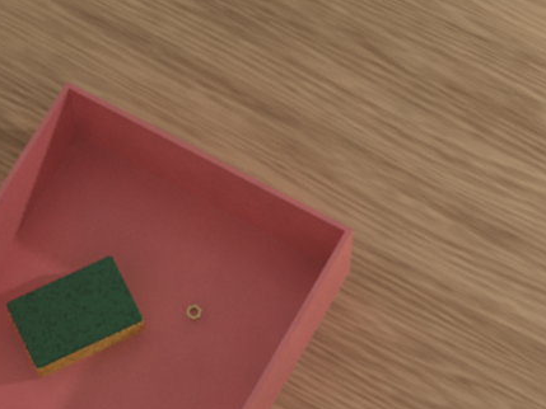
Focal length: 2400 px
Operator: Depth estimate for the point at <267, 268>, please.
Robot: about 7.5 ft
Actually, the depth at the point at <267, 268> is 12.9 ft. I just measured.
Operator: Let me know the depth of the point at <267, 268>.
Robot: 12.9 ft
